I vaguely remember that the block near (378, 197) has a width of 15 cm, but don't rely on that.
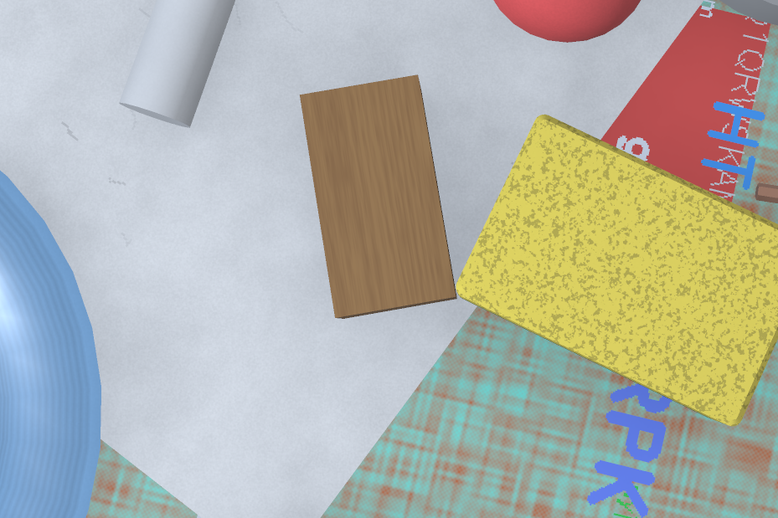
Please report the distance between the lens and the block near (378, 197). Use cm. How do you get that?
Real size ≈ 3.9 cm
Edges: (317, 207), (437, 187)
Apparent size = √((437 - 317)² + (207 - 187)²) = 122 px
Focal length ≈ 1360 px
Distance from the camera = focal length · real size / apparent size = 1360 · 3.9 / 122 = 43.5 cm
